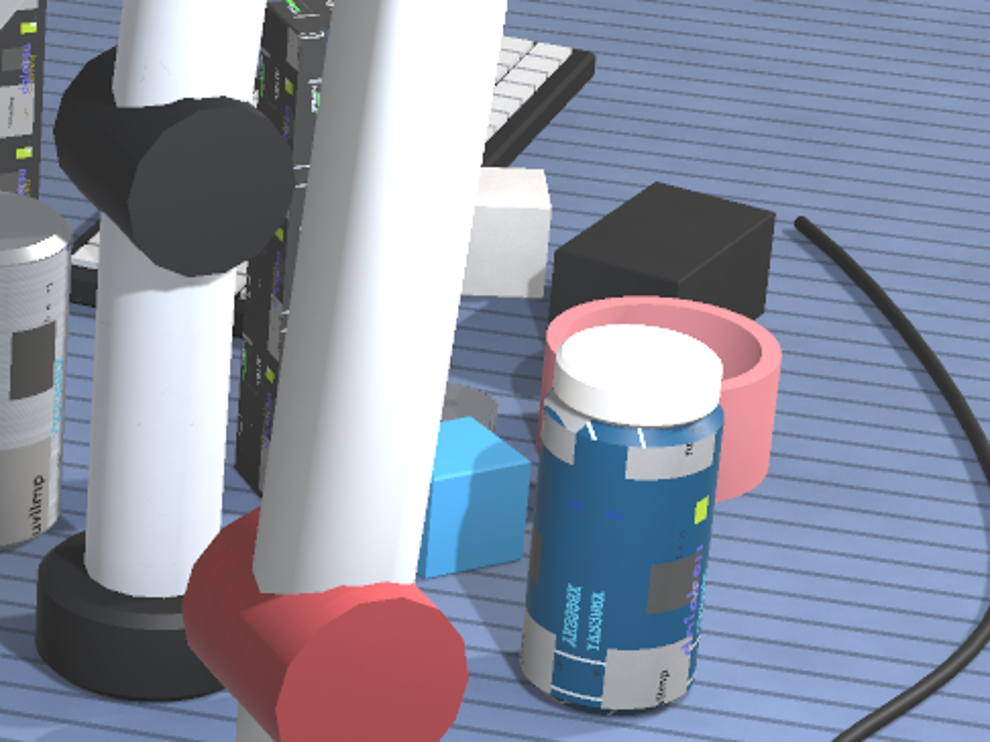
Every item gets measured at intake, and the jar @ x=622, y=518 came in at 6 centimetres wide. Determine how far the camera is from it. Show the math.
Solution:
Physical size = 6.0 cm (your figure)
Opposite edges: (534, 510), (710, 530)
Size in pixels = √((710 - 534)² + (530 - 510)²) = 177 px
Focal length ≈ 4730 px
Distance from the camera = focal length × physical size / size in pixels = 4730 × 6.0 / 177 = 160.3 cm
